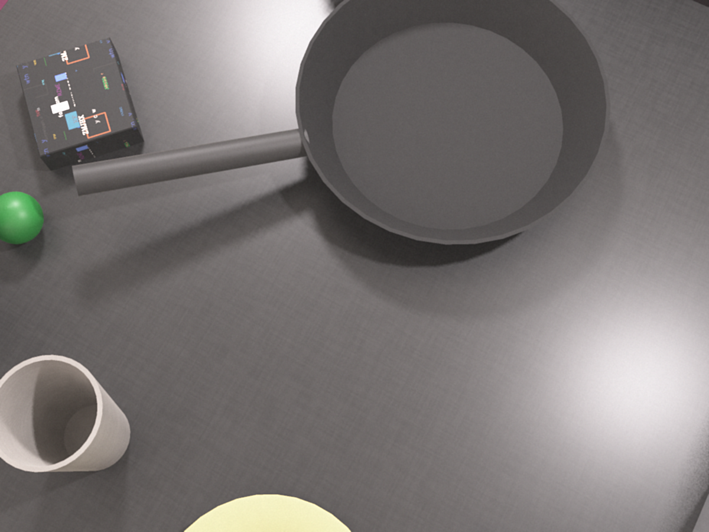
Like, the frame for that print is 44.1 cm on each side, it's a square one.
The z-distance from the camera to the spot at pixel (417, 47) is 73.2 cm.
